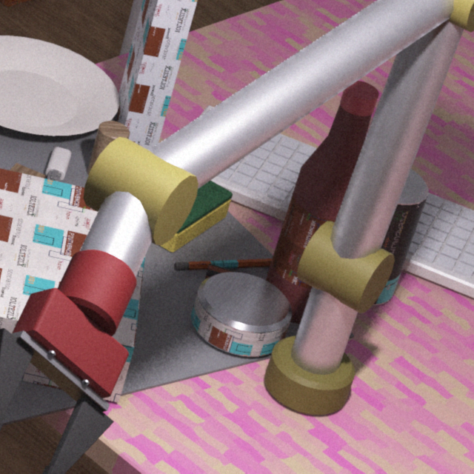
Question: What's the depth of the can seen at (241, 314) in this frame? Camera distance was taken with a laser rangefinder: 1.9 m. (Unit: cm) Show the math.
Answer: Depth ≈ 190.0 cm (your figure)
There's nothing to calculate: the depth is 190.0 cm.
